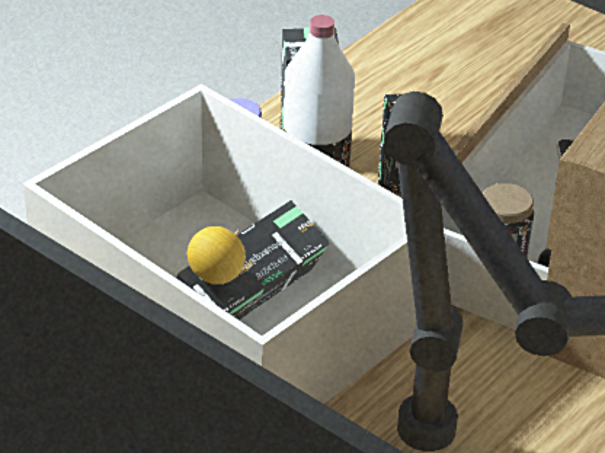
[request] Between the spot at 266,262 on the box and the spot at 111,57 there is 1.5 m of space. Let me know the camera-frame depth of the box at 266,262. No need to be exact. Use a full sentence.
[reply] The scene depth at the box at 266,262 is 1.7 m.
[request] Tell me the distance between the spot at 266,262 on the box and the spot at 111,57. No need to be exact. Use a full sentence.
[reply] The spot at 266,262 on the box and the spot at 111,57 are 1.5 m apart.
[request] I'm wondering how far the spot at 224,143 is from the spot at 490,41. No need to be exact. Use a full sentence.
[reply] Going straight from the spot at 490,41 to the spot at 224,143 covers 0.5 m.
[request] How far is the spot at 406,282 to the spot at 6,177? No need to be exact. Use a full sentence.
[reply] The direct distance between the spot at 406,282 and the spot at 6,177 works out to 1.3 m.
